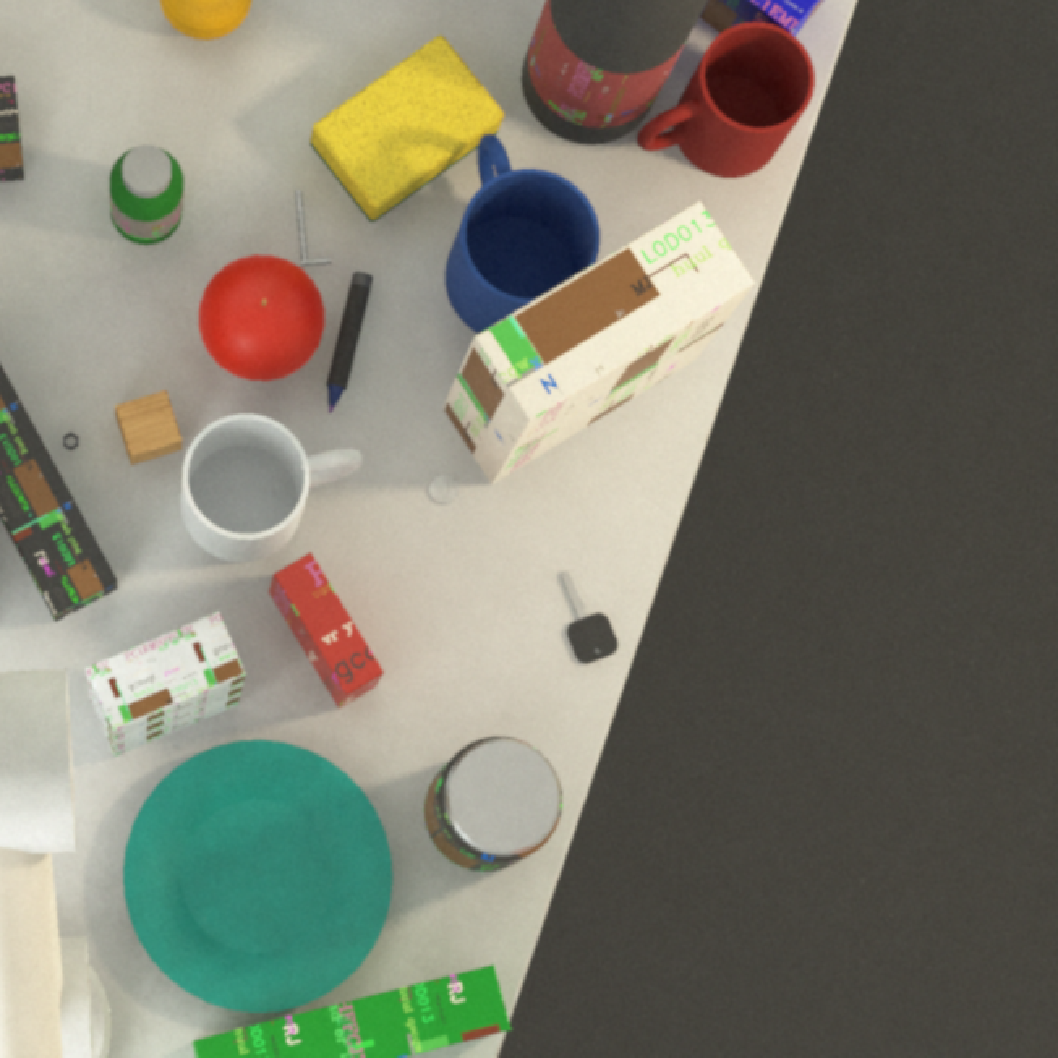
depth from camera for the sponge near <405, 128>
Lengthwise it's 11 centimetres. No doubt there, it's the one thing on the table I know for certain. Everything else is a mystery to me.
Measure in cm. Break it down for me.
Physical size ≈ 11.0 cm, as given
Opposite edges: (338, 177), (476, 77)
Size in pixels = √((476 - 338)² + (177 - 77)²) = 170 px
Focal length ≈ 3340 px
Distance from the camera = focal length × physical size / size in pixels = 3340 × 11.0 / 170 = 216.1 cm
